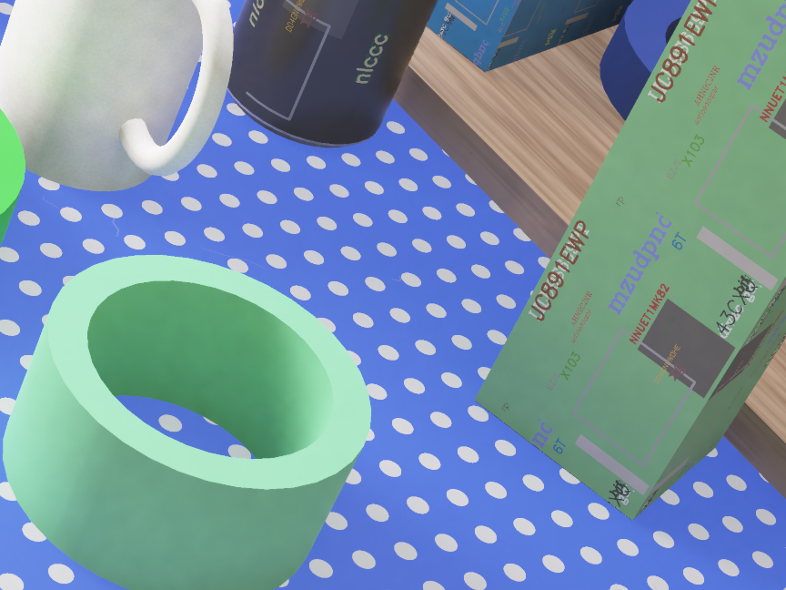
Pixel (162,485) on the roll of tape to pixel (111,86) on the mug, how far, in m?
It's about 0.188 metres.
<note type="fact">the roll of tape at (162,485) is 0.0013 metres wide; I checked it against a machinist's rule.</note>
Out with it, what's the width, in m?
That 0.0013 metres doesn't fit this picture. I'd estimate 0.097 metres.
